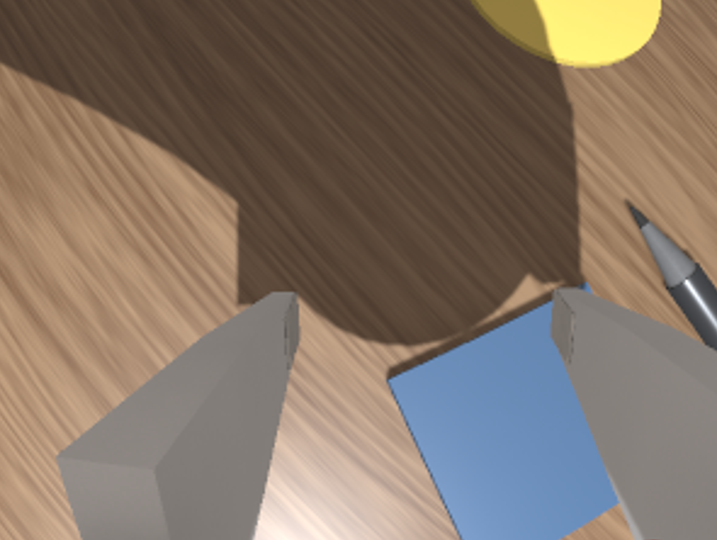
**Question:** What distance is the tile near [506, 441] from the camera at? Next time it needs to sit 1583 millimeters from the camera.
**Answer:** It's about 200 millimeters away.

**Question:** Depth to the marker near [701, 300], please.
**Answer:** The marker near [701, 300] sits about 205 millimeters away.

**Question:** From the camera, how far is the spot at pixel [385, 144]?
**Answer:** Close to 220 millimeters.

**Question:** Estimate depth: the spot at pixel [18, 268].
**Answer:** I'd say 201 millimeters.

